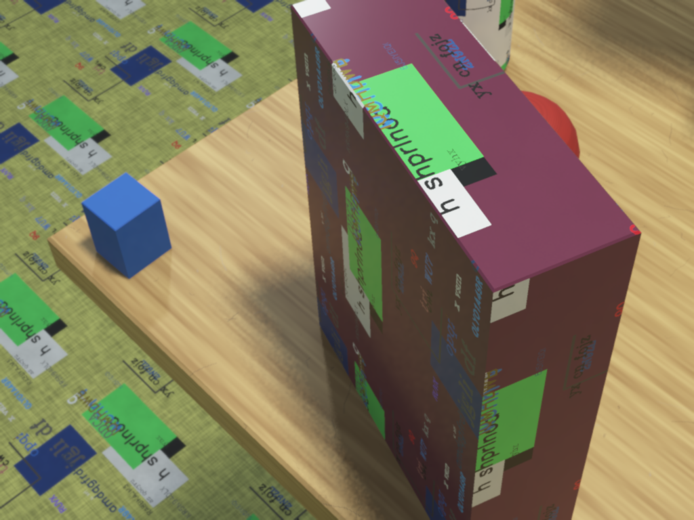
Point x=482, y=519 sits 50.7 cm from the camera.
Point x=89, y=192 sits 191.6 cm from the camera.
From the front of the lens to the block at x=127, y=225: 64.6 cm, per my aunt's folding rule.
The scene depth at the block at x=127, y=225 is 64.6 cm.
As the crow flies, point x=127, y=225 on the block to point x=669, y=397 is 30.7 cm.
